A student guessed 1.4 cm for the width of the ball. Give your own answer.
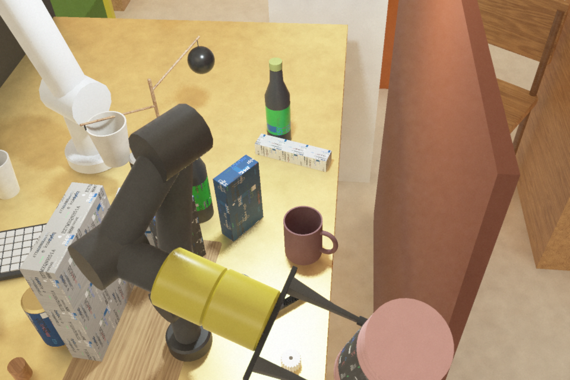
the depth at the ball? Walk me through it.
True size ≈ 6.4 cm
Edges: (191, 50), (211, 70)
Size in pixels = sqrt((211 - 191)^2 + (70 - 50)^2) = 28 px
Focal length ≈ 580 px
Depth = focal length * true size / size in pixels = 580 * 6.4 / 28 = 132.6 cm
